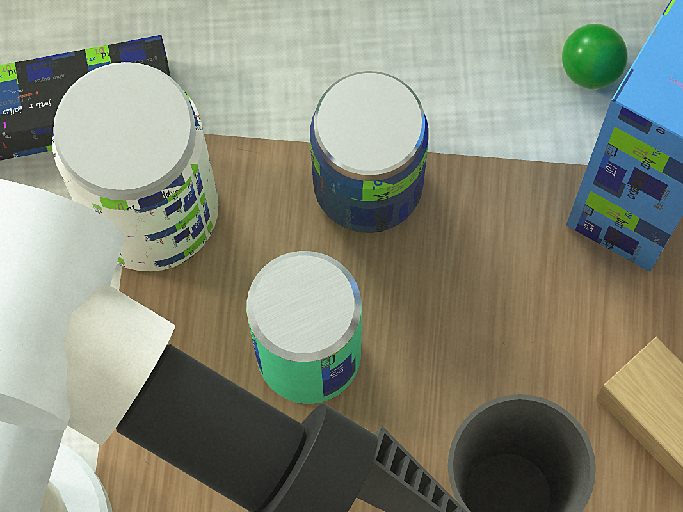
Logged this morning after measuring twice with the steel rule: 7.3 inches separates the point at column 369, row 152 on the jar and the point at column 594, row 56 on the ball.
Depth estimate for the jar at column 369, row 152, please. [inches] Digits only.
42.7
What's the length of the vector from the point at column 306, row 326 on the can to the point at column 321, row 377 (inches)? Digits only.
2.1
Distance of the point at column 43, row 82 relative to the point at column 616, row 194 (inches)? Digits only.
14.5
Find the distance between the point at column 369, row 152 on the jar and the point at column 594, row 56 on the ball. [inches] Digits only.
7.3
